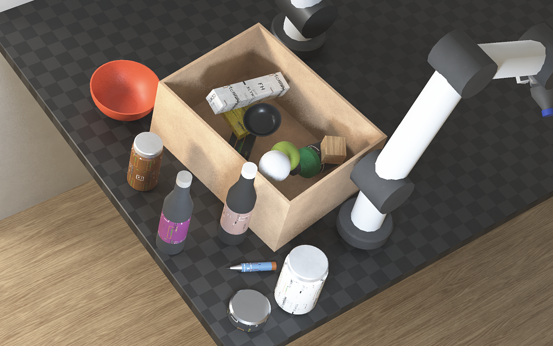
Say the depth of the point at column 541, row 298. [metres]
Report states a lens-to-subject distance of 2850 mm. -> 2.85 m
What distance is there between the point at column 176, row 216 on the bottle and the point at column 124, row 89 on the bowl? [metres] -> 0.33 m
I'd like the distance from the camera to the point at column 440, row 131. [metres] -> 2.24 m
